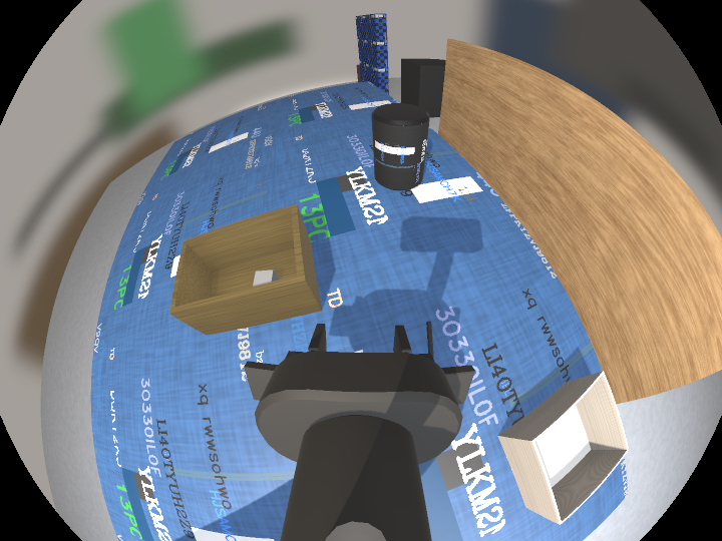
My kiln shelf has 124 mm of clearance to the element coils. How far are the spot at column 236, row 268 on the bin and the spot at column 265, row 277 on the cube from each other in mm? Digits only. 67
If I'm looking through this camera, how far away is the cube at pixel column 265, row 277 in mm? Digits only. 242
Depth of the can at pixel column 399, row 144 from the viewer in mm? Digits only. 263
